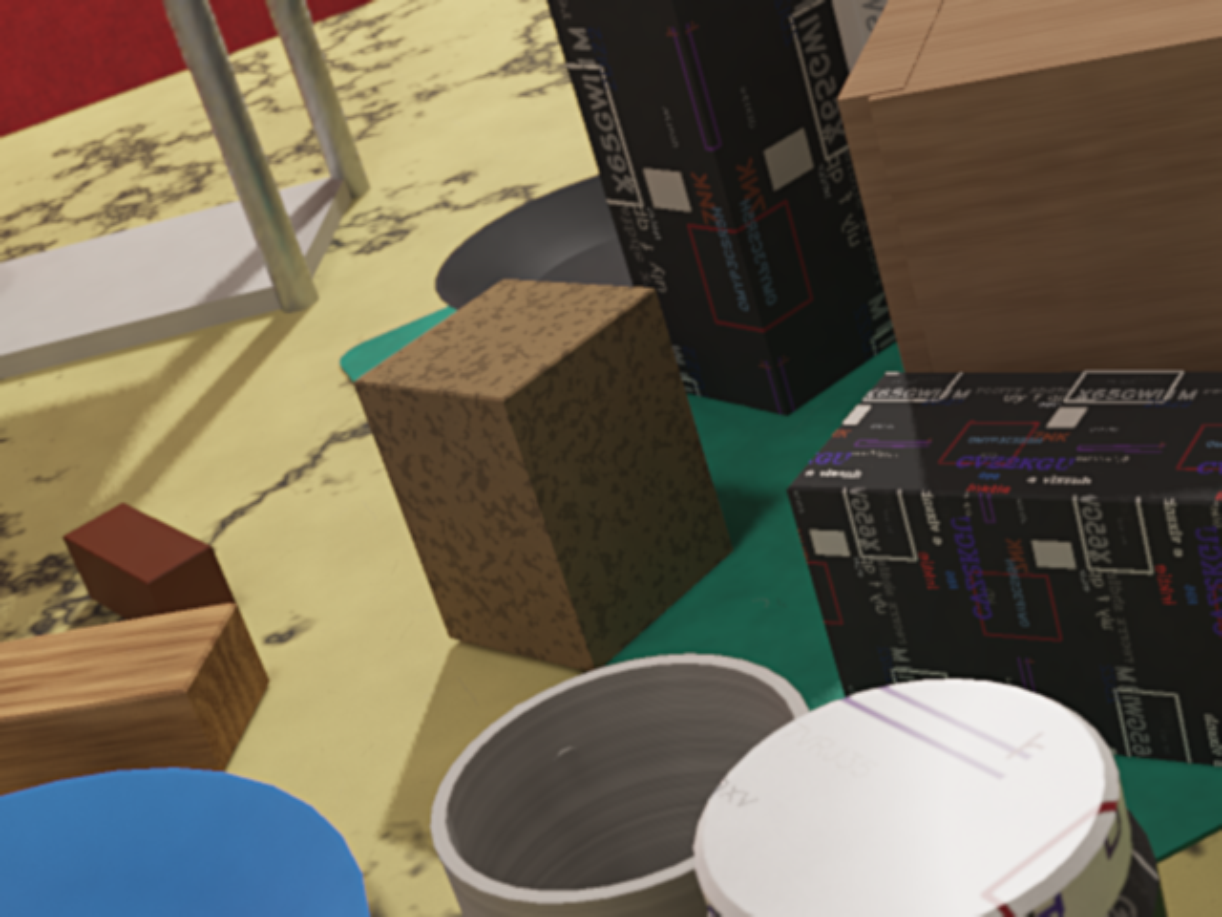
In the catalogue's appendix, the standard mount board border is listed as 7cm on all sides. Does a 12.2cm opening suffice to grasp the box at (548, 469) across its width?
yes
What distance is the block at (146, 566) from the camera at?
72.2cm
